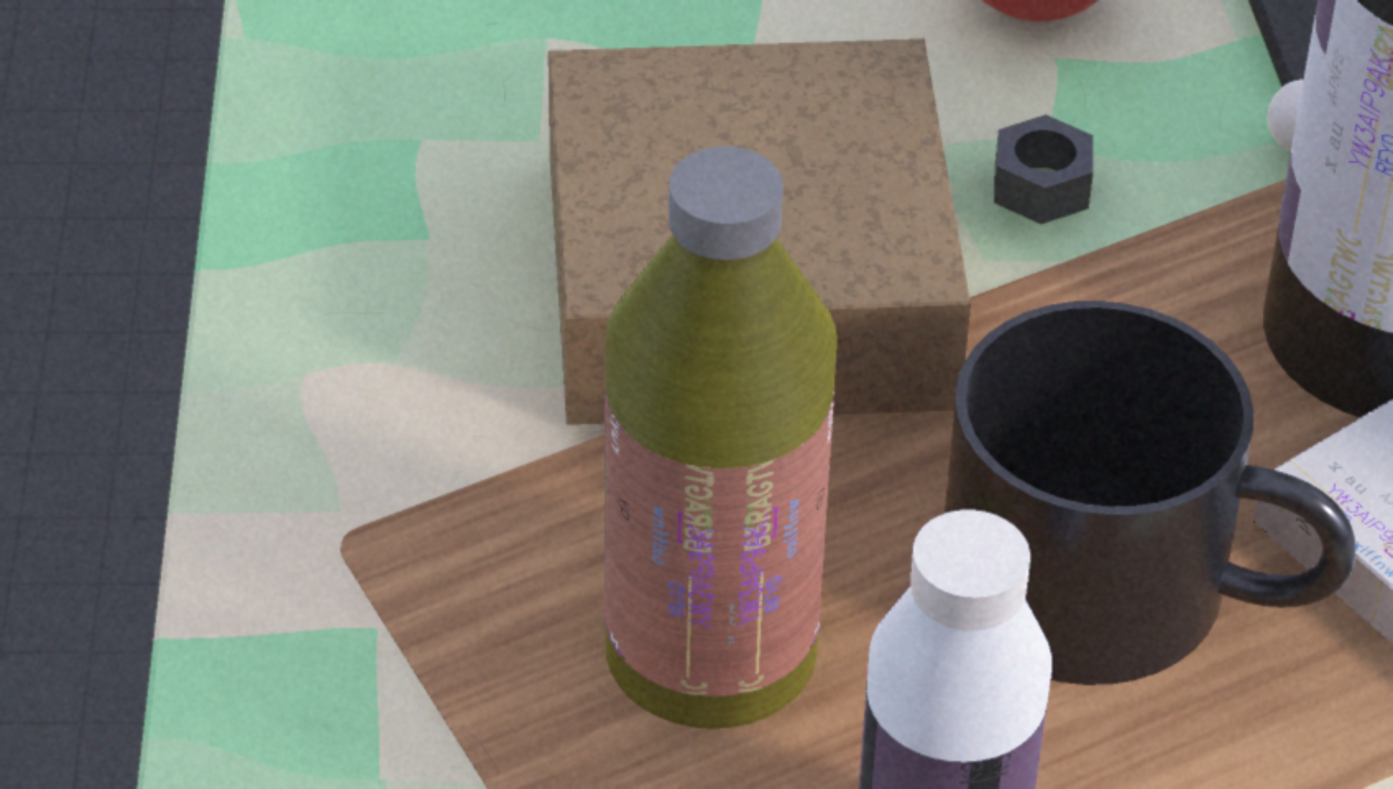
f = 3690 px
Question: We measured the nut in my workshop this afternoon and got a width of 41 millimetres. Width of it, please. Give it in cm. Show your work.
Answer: Real size: about 4.1 cm (from the question)
No estimate is needed, so the answer is 4.1 cm.
